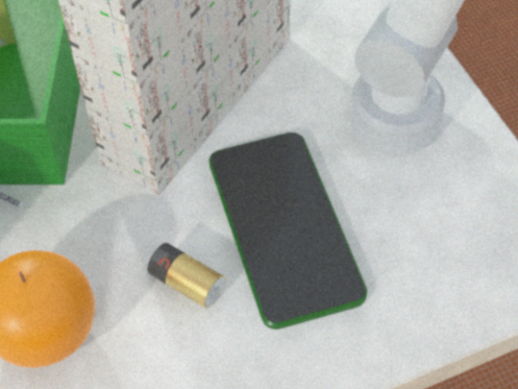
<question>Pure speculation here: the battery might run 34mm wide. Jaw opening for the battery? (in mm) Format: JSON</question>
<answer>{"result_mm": 25}</answer>
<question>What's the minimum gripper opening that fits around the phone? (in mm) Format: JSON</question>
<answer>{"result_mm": 77}</answer>
